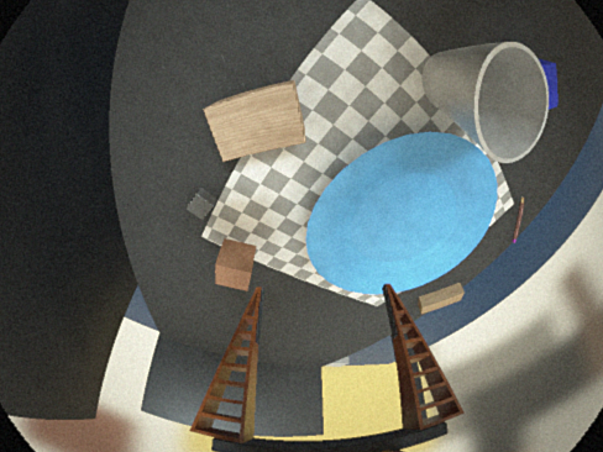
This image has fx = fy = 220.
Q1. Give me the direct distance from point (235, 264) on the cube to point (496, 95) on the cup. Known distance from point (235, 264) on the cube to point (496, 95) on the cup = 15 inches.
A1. A straight line from point (235, 264) on the cube to point (496, 95) on the cup would be 15 inches long.

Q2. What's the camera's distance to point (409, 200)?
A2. The range from the camera to point (409, 200) is 10.5 inches.

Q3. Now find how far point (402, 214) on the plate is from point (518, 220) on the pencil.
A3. The straight-line distance between point (518, 220) on the pencil and point (402, 214) on the plate is 11.8 inches.

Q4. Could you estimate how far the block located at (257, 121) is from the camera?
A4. The distance from the camera to the block located at (257, 121) is 6.6 inches.

